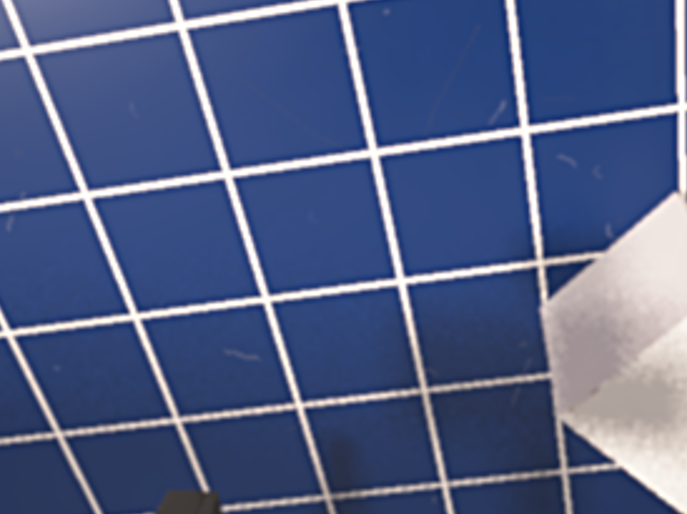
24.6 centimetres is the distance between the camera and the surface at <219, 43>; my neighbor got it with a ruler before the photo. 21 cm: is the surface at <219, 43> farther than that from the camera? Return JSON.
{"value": true}
